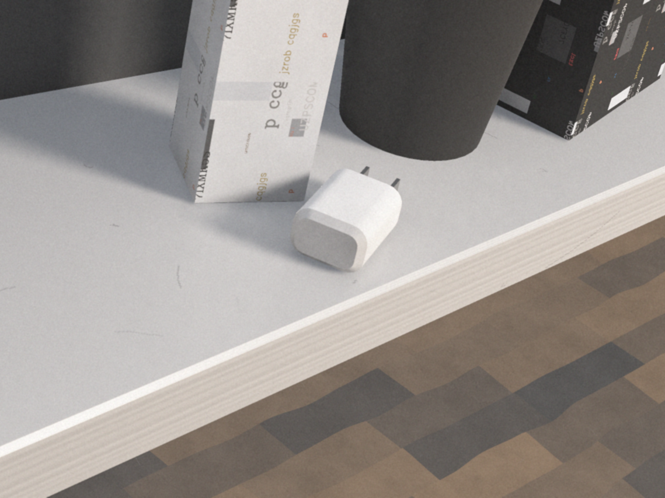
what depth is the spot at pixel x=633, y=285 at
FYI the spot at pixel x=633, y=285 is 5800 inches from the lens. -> It looks closer to 86 inches, so I'd double-check that 5800 inches.
